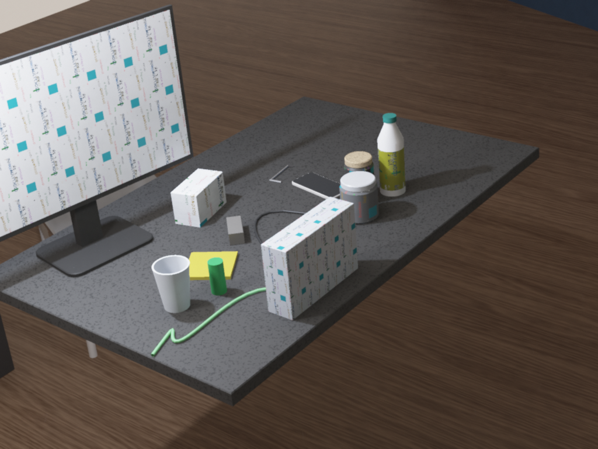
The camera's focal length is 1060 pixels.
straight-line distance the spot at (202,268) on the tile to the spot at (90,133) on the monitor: 0.37 m
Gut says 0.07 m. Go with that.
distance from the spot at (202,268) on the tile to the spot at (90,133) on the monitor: 0.37 m
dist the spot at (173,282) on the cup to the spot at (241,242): 0.29 m
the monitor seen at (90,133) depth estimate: 2.23 m
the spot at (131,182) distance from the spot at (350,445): 1.19 m
